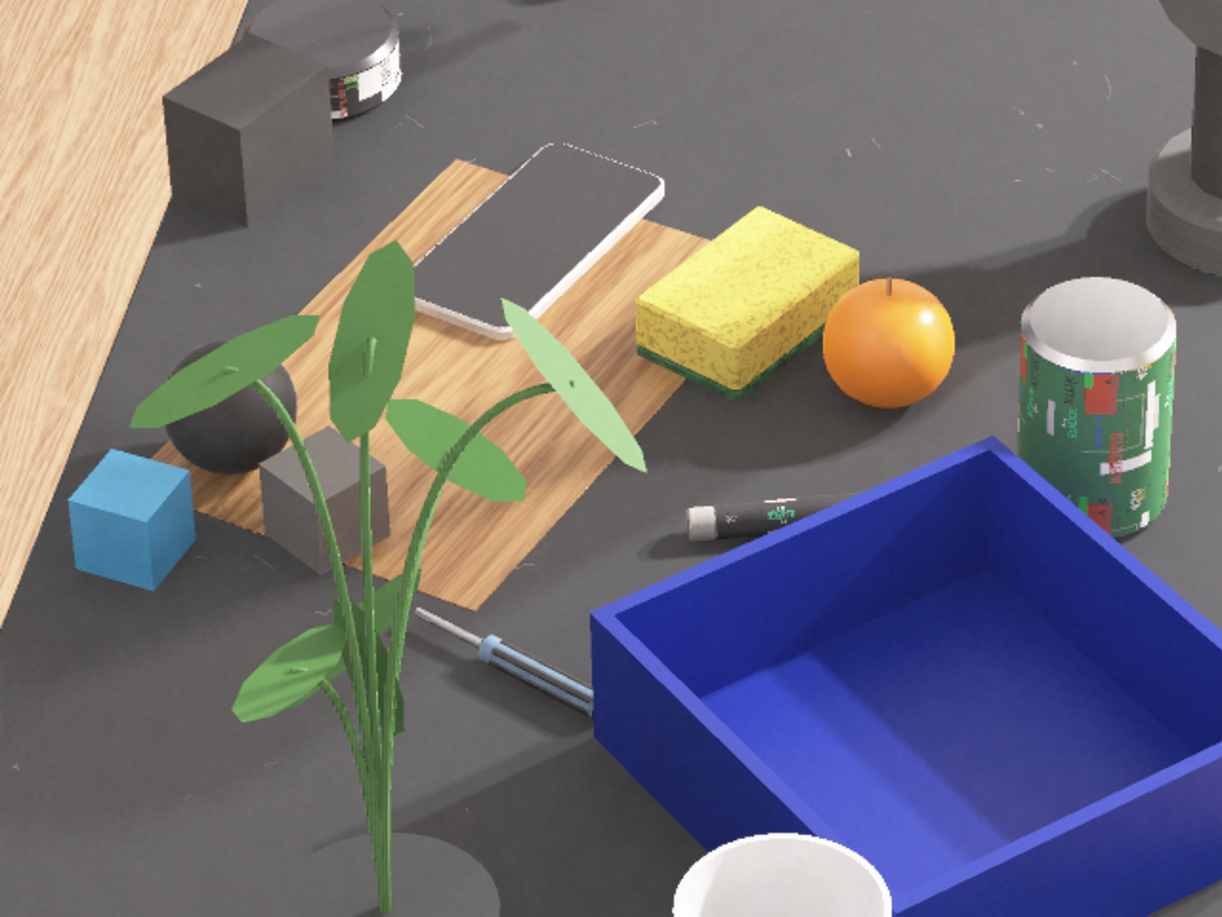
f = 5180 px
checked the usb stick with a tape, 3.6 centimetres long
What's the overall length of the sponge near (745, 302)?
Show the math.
Depth ≈ 263.2 cm
Edge pixels: (665, 367), (829, 239)
Apparent span = sqrt((829 - 665)^2 + (367 - 239)^2) = 208 px
Real span = depth * apparent span / focal length = 263.2 * 208 / 5180 = 10.6 cm
